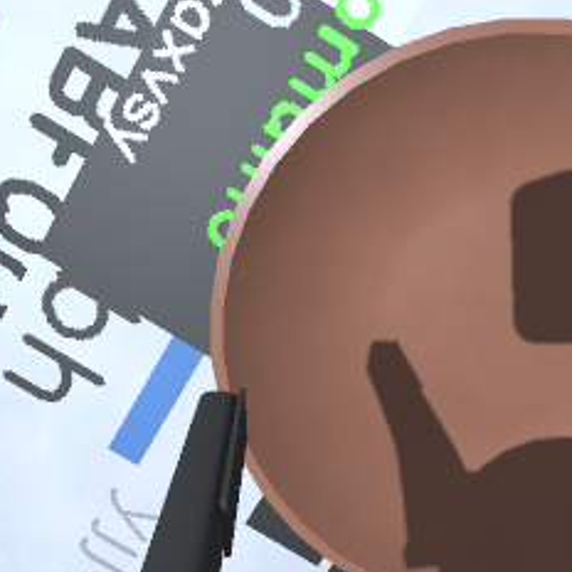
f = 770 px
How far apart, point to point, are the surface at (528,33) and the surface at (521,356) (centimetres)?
8.1
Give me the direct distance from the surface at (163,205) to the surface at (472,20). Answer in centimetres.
9.1
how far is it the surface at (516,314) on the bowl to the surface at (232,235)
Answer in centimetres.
7.7
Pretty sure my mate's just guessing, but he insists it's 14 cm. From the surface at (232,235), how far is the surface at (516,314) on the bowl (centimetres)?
7.7
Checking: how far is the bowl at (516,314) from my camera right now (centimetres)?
19.7
